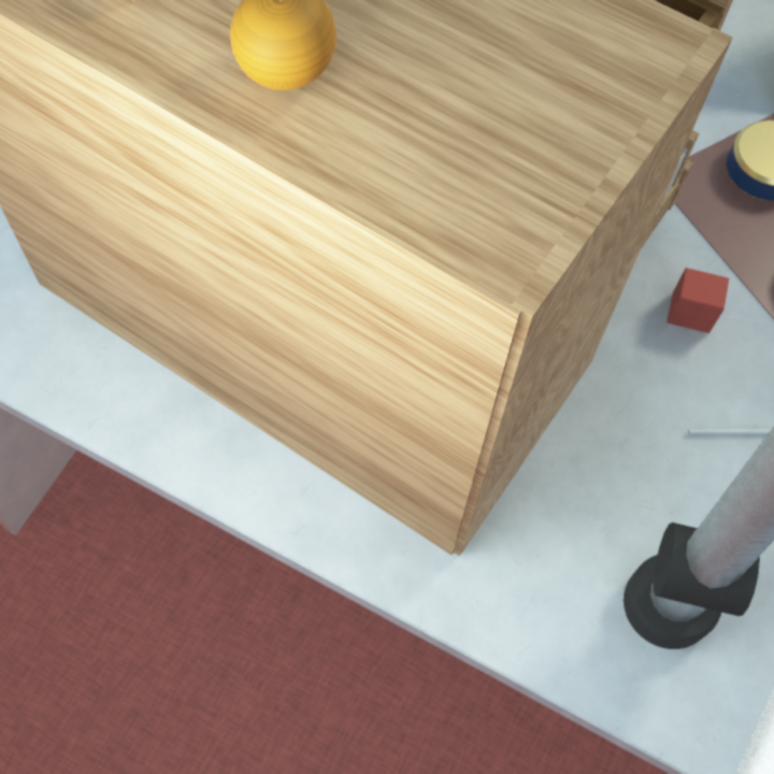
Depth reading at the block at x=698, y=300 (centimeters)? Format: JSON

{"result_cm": 104.2}

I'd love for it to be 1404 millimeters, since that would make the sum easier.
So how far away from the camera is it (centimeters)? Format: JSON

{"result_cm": 104.2}

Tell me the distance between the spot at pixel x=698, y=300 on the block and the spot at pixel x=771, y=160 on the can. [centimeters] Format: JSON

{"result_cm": 20.6}

